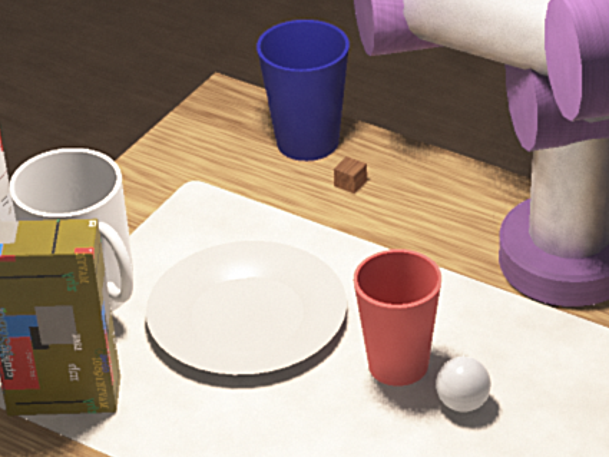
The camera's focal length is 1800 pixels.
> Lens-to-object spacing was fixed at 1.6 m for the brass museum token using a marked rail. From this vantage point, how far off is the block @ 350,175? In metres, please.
roughly 1.63 m
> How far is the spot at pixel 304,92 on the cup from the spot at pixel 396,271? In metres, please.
roughly 0.25 m
